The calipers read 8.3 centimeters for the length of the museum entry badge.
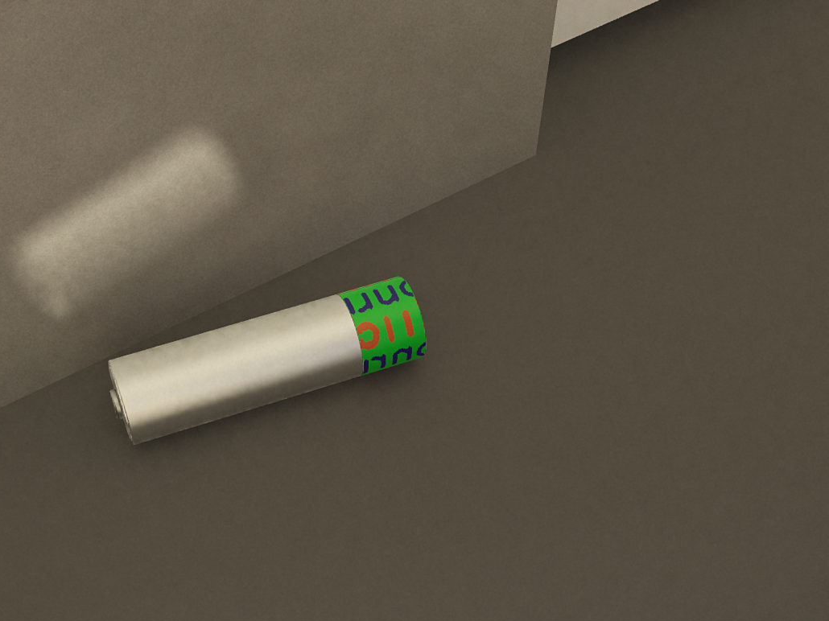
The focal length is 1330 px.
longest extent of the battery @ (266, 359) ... 6.6 centimeters
